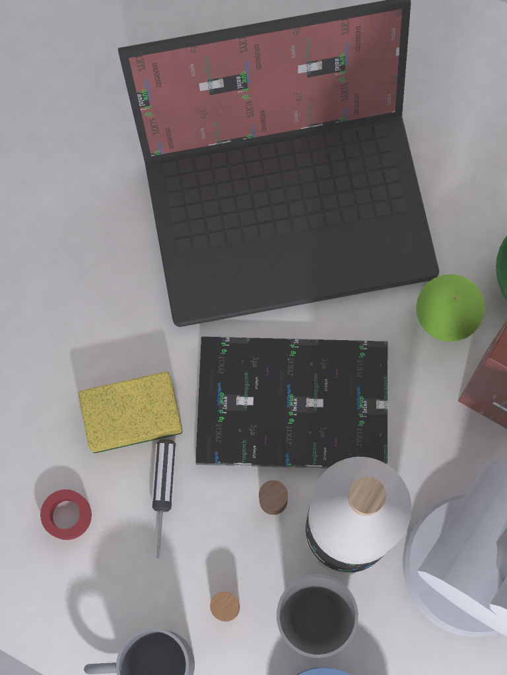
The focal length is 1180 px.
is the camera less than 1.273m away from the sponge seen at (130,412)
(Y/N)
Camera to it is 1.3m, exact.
N
